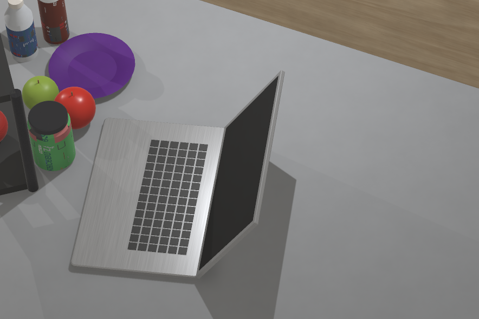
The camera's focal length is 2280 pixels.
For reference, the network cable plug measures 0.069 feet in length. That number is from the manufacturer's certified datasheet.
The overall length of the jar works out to 0.5 feet.
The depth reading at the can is 14.8 feet.
